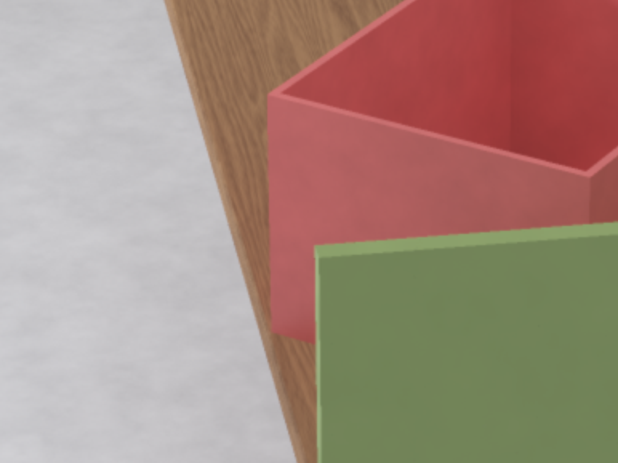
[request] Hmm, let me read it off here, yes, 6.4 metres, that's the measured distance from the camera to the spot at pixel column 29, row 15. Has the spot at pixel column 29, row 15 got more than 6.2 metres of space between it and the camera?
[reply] Yes
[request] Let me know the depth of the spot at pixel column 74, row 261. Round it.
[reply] 5.7 metres
